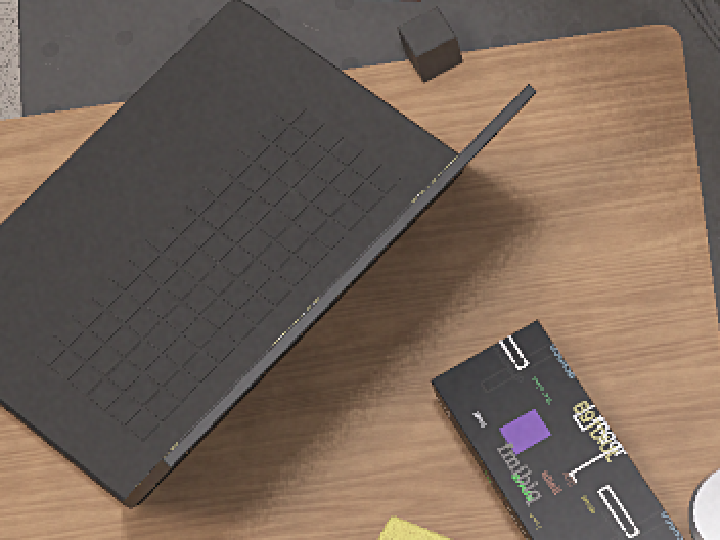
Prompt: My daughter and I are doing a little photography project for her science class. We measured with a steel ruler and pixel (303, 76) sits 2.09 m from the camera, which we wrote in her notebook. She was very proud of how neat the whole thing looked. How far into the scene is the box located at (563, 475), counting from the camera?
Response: approximately 1.91 m

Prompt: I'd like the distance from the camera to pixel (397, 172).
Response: approximately 2.04 m

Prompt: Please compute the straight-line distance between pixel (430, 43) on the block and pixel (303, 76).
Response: approximately 0.08 m

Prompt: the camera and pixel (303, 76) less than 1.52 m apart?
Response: no

